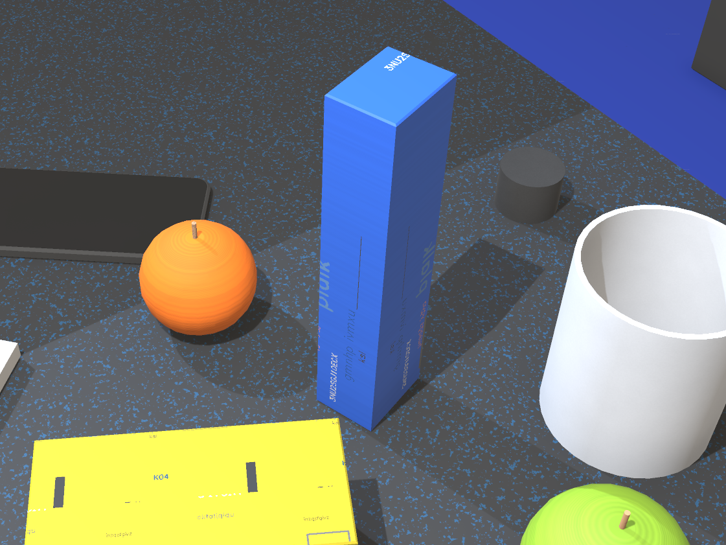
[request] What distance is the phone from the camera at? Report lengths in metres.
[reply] 0.668m.
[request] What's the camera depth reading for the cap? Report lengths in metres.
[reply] 0.661m.
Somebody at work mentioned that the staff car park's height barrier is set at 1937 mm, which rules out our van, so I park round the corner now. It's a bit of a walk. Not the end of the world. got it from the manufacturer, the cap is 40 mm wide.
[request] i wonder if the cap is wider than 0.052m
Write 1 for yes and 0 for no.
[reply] 0
